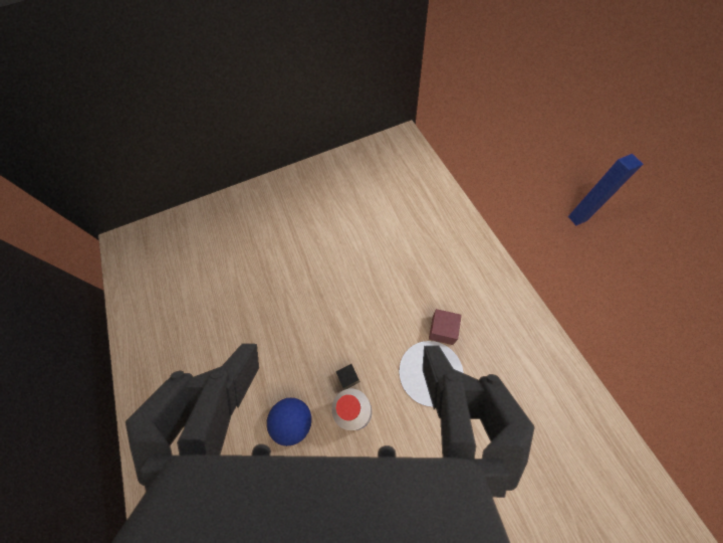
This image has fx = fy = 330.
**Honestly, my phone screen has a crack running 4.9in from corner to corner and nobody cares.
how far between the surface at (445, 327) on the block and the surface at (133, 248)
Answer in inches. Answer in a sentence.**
That's roughly 25.2in.

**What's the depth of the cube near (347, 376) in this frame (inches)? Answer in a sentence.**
That's 20.9in.

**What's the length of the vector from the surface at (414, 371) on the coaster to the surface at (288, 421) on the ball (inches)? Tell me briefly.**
About 8.3in, straight-line.

